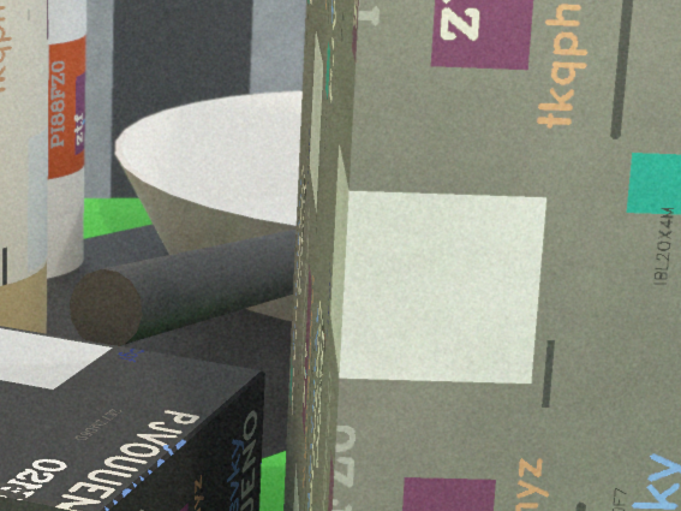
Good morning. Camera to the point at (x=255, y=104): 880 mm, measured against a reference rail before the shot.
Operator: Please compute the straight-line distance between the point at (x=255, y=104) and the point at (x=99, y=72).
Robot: 3070 mm
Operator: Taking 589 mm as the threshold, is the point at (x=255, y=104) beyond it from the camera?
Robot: yep
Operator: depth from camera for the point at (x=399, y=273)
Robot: 301 mm
